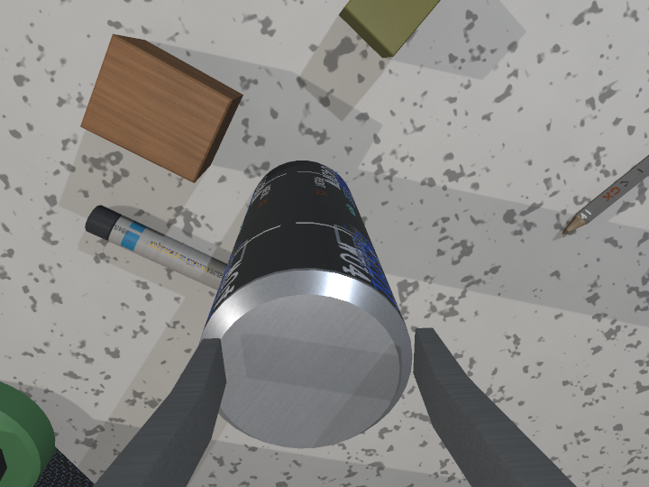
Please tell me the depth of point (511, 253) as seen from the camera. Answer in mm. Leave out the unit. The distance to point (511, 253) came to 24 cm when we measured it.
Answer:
240
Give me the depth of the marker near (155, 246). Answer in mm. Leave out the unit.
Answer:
213
